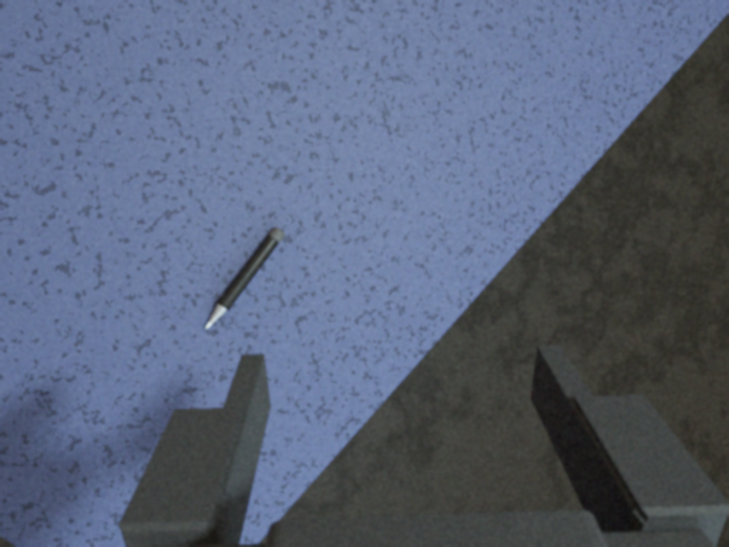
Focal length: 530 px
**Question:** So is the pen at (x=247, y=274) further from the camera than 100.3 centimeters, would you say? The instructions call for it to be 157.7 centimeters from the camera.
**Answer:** no

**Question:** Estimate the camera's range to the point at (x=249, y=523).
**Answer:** roughly 40.4 centimeters

